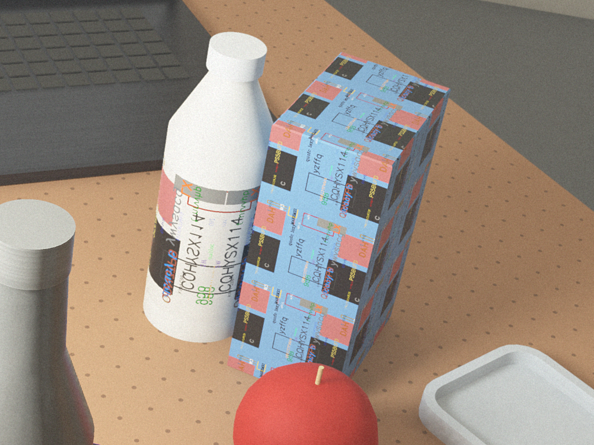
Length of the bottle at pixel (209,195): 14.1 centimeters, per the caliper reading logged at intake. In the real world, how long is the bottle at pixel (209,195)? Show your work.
Real span = 14.1 cm (your figure)
No estimate is needed, so the answer is 14.1 cm.
